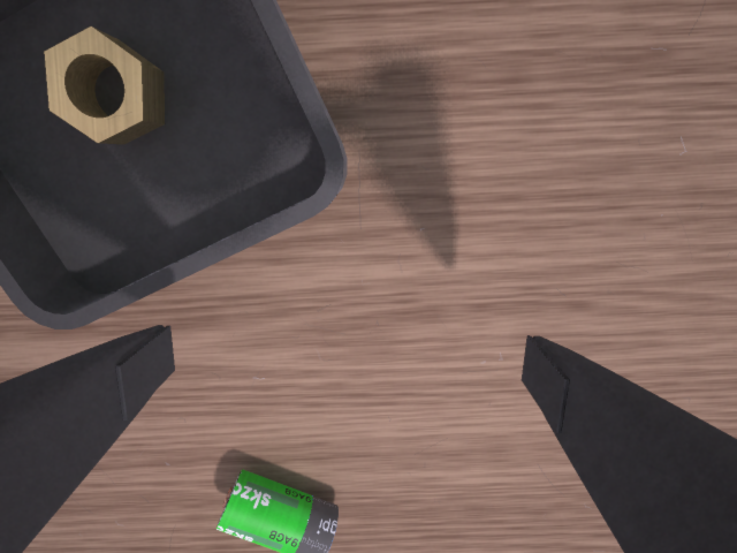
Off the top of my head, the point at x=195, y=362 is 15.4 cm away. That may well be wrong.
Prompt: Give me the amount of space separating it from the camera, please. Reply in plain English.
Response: 19.5 cm, roughly.

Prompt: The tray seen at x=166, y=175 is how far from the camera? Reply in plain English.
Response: The depth is 17.1 cm.

